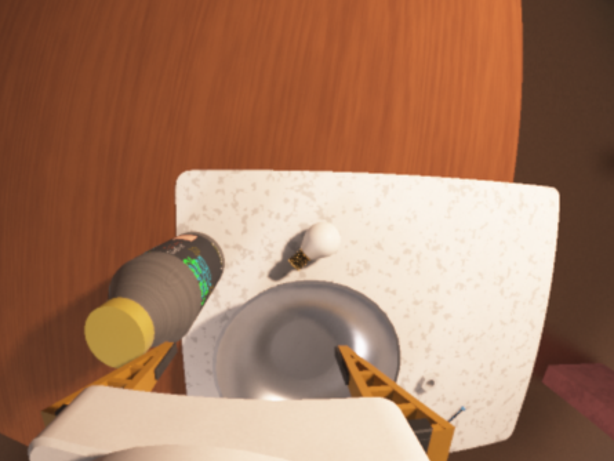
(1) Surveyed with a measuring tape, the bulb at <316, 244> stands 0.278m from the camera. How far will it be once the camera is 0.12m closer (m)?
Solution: Going by the figure you gave, it's 0.158m.
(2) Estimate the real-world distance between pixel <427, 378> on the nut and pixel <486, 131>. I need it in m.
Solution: 0.246m
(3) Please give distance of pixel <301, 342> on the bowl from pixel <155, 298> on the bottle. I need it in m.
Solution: It comes to 0.179m.
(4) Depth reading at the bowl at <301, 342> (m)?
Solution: That's 0.312m.
